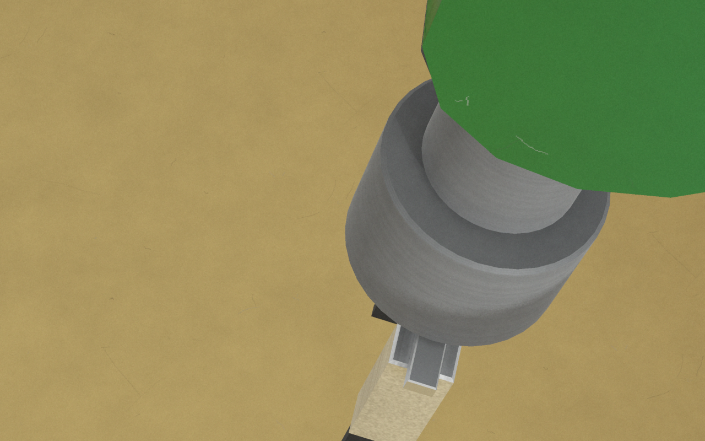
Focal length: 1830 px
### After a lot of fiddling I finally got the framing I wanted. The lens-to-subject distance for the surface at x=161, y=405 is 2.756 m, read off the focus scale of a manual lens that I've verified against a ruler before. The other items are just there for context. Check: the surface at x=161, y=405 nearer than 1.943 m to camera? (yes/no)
No.

